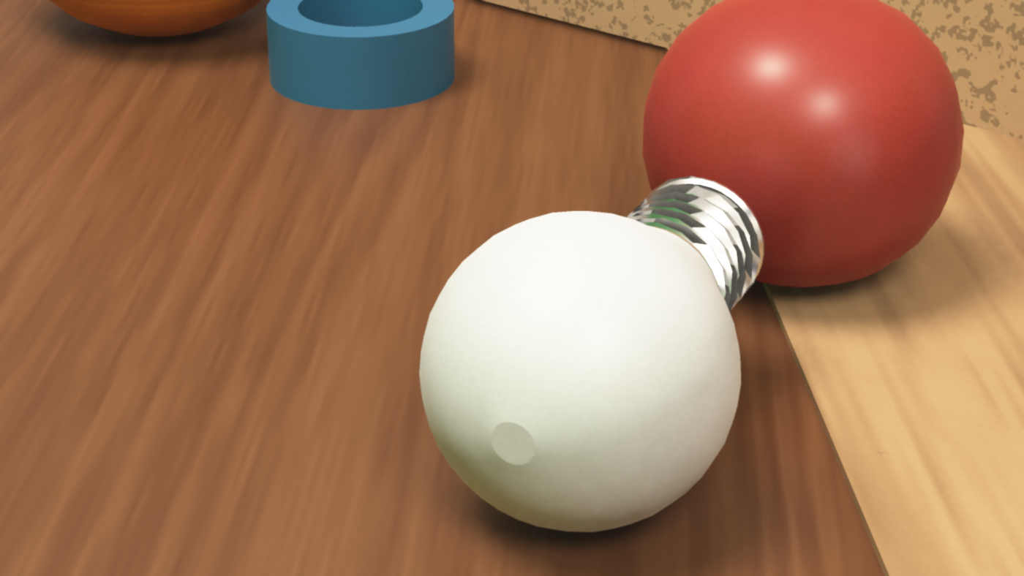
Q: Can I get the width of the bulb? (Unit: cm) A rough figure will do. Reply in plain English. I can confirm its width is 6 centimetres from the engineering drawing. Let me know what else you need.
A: It's 6 centimetres, as stated.
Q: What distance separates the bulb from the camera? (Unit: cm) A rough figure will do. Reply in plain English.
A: It's 37 centimetres away.
